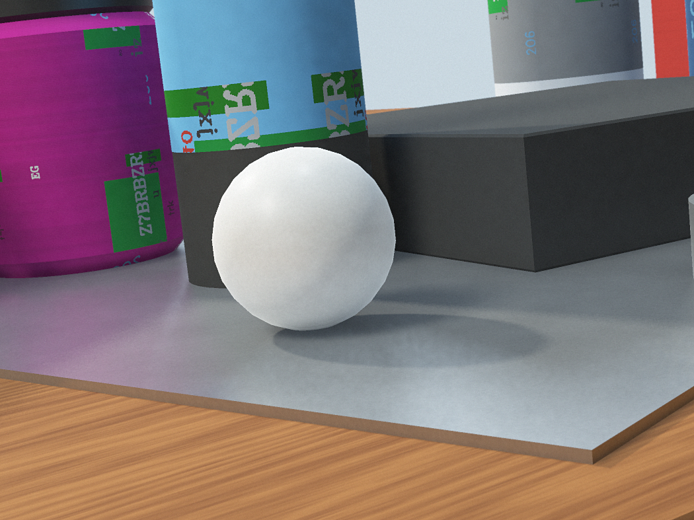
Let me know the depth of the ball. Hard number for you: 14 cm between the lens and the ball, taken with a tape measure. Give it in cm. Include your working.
Distance from the camera = 14.0 cm (as stated)
So the depth is 14.0 cm.
